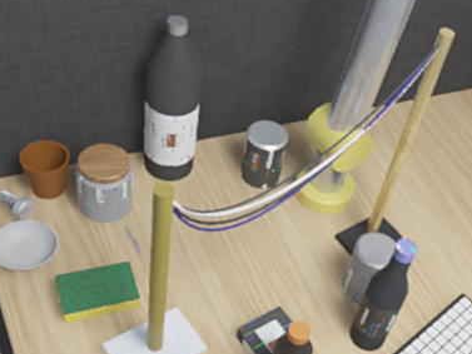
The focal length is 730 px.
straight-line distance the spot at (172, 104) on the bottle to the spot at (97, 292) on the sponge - 0.321 m
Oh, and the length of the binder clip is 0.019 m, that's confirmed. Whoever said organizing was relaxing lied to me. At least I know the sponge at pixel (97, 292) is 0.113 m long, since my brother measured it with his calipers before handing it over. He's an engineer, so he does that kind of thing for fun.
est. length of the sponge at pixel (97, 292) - 0.113 m
